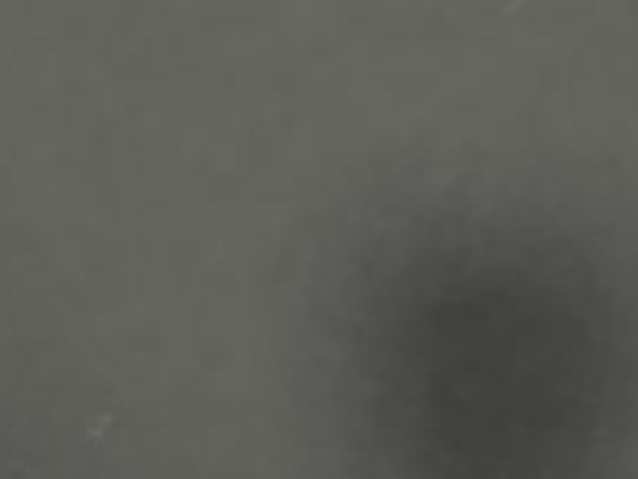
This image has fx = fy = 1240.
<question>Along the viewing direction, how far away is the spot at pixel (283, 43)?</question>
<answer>14.5 centimeters</answer>
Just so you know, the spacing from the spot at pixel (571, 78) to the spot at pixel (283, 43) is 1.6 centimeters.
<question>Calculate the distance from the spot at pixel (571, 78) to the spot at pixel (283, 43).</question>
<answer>1.6 centimeters</answer>
